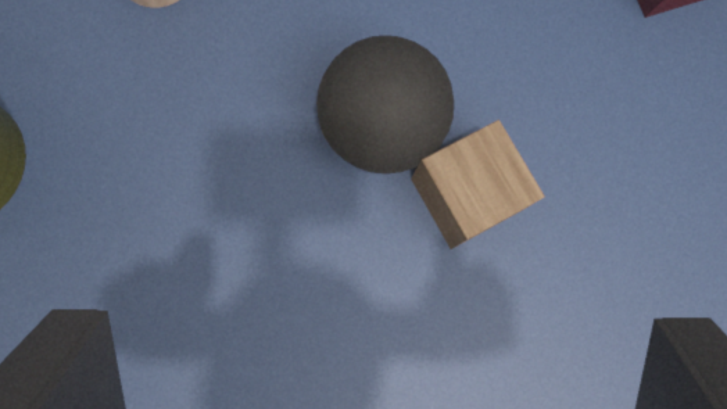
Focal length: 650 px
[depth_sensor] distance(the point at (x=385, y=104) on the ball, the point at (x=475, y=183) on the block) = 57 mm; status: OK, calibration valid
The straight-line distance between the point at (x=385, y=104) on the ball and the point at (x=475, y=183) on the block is 57 mm.
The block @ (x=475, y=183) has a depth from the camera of 298 mm.
